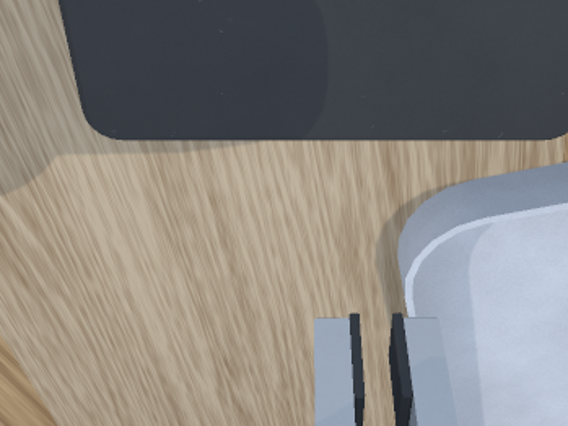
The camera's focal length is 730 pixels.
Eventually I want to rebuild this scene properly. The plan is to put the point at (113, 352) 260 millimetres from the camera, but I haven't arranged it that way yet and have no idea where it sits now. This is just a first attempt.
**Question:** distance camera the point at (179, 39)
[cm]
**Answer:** 19.7

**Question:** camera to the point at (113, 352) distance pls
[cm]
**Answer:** 28.7

